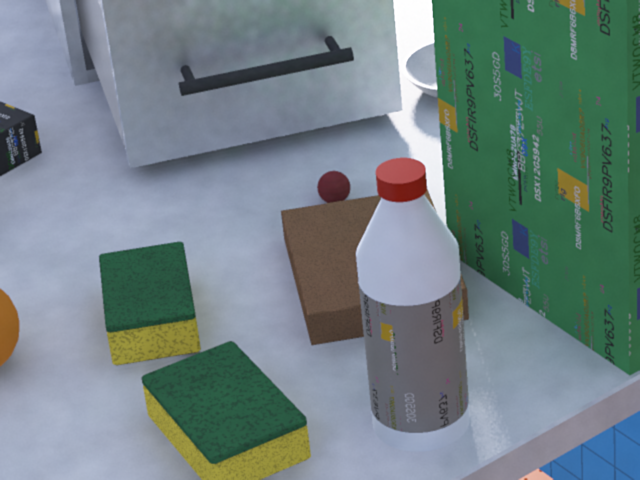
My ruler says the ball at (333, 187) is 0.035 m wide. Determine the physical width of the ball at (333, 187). It's 0.035 m, as stated.
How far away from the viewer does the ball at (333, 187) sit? The depth is 2.034 m.
